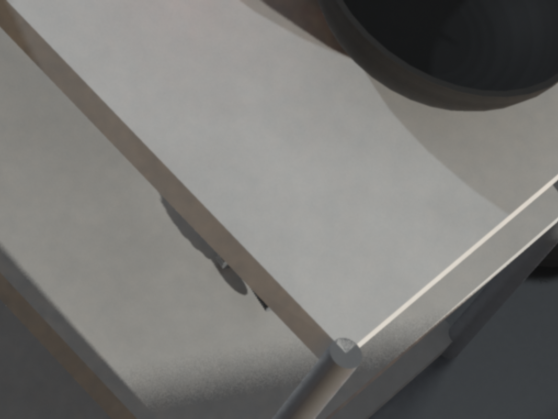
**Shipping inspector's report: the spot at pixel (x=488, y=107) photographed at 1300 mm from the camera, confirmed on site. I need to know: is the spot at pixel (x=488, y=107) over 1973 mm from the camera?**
No

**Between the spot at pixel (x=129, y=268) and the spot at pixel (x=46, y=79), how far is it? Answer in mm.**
Roughly 146 mm

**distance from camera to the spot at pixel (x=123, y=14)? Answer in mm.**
Roughly 1301 mm

